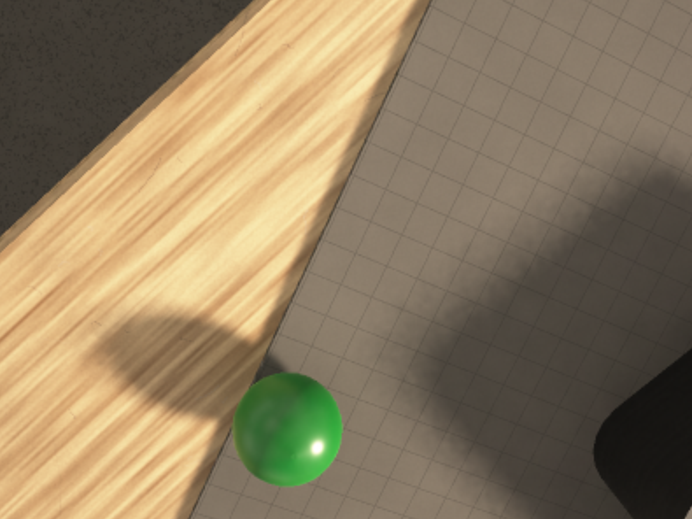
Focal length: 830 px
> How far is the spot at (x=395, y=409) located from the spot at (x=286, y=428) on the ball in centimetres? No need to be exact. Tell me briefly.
5 centimeters
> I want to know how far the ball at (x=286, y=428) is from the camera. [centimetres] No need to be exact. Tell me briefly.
Close to 21 centimeters.
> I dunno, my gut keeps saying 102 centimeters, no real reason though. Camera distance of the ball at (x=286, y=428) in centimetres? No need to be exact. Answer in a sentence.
Its depth is about 21 centimeters.
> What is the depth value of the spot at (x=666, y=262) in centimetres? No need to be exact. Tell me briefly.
Maybe 25 centimeters.
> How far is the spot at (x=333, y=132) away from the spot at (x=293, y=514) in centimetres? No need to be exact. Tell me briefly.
Around 11 centimeters, point to point.
